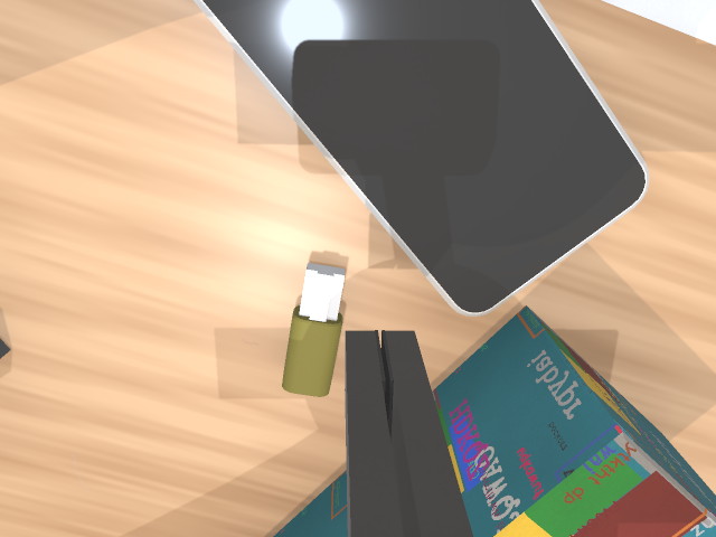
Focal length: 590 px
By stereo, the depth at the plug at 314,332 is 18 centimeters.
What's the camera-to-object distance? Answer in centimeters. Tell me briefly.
The stated value is 18 cm.
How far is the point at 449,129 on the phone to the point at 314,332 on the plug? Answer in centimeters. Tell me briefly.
Straight line: 7.2 cm.
